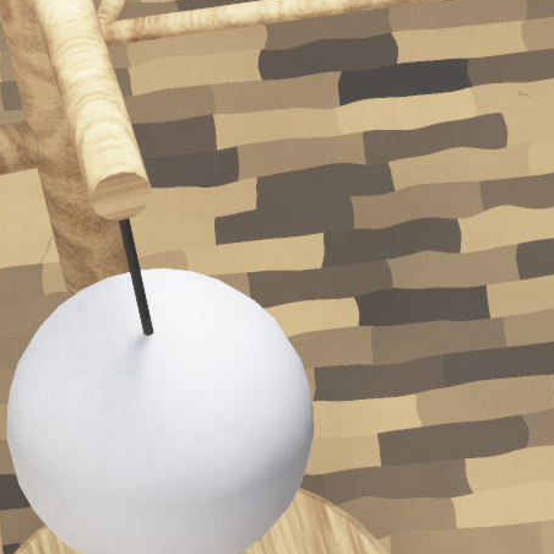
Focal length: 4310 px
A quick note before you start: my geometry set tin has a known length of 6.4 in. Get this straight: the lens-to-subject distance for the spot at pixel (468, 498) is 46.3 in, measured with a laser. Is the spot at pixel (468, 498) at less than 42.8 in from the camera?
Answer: Nope.
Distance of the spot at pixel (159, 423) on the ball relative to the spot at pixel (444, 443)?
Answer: 17.6 in.
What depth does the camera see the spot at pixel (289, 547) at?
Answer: 45.5 in.
